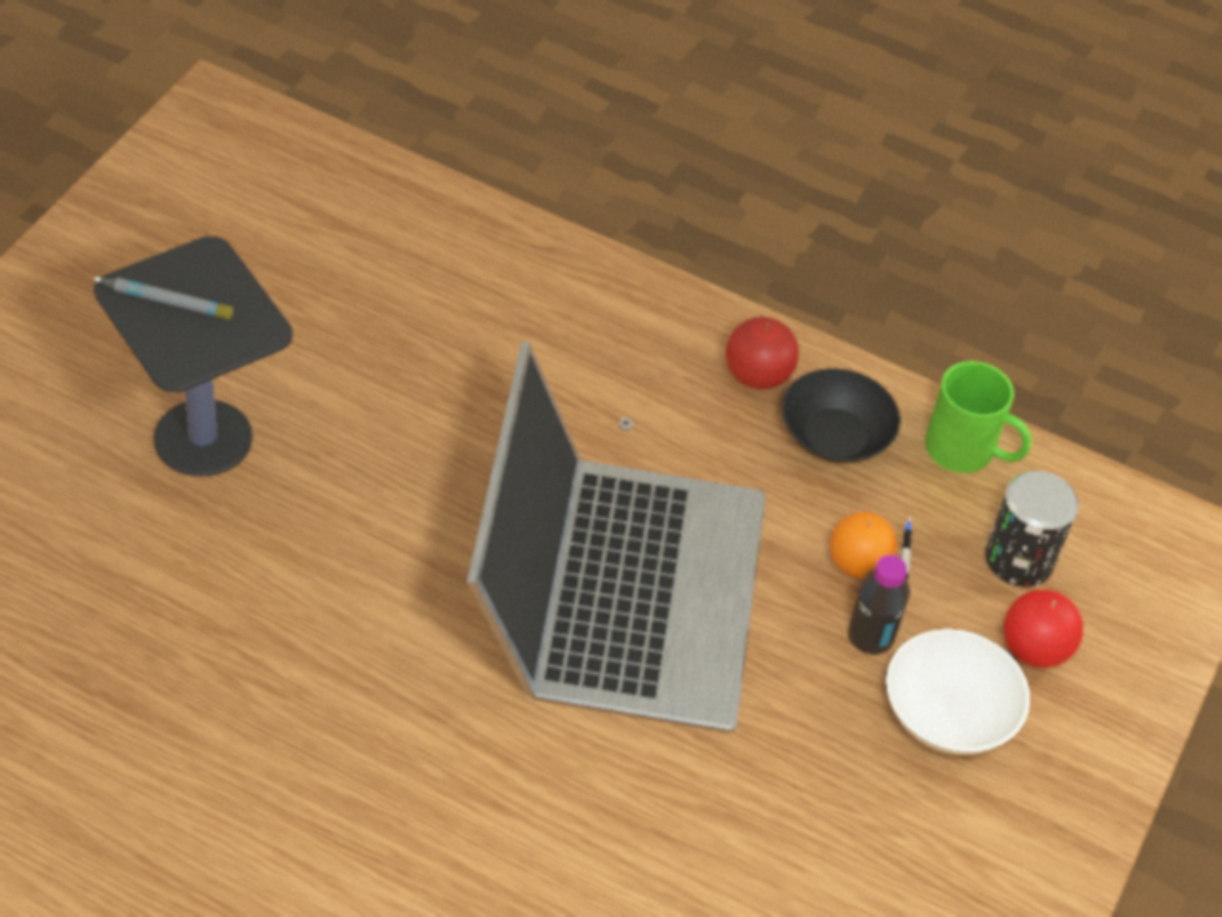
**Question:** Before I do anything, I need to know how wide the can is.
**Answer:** 0.07 meters

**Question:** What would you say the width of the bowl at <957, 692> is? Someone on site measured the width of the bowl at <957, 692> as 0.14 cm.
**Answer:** I think there's been a mix-up: it looks like 0.14 meters, not 0.14 cm.

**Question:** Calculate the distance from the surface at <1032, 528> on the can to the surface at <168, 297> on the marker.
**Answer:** 0.88 meters

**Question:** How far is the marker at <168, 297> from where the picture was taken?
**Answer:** 2.24 meters

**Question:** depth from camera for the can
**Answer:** 2.29 meters

